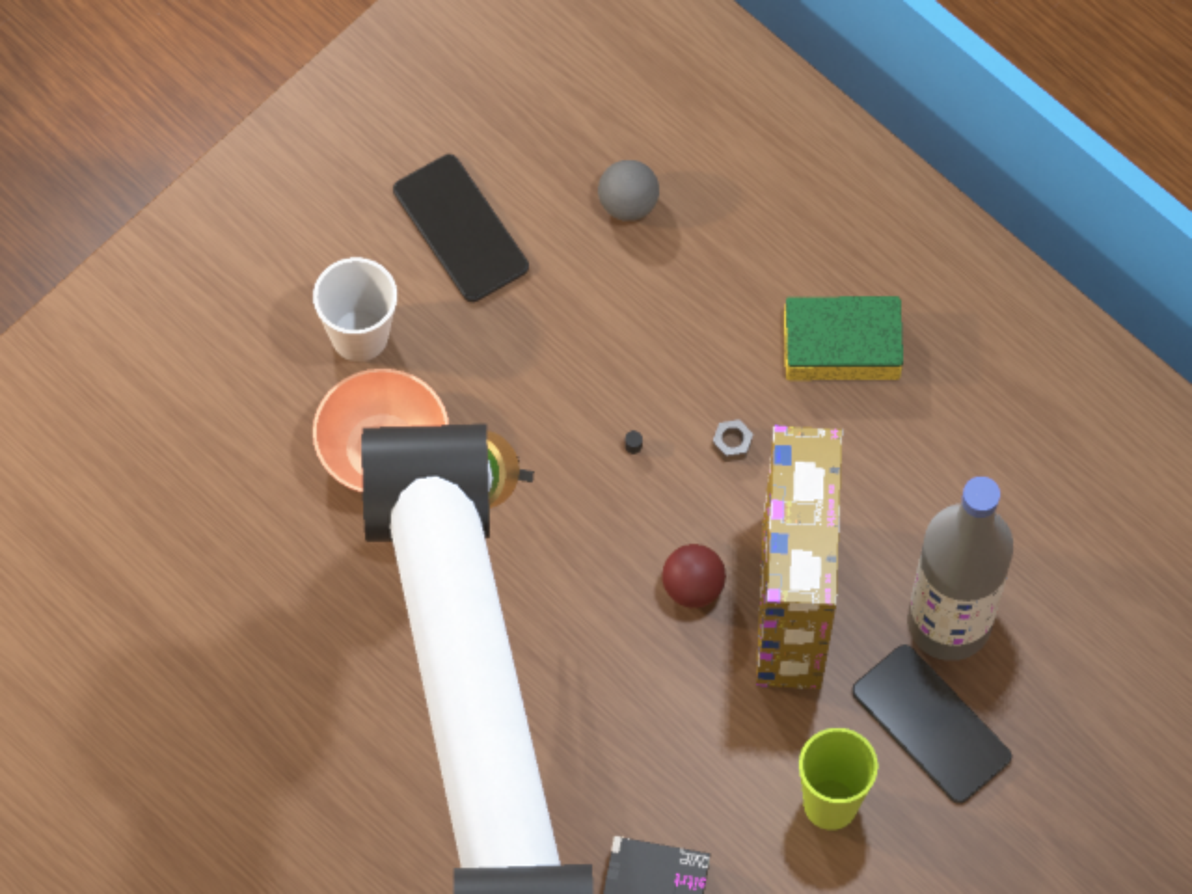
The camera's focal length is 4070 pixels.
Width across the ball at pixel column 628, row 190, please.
0.05 meters
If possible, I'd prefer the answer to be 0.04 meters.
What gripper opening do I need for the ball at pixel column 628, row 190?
0.05 meters
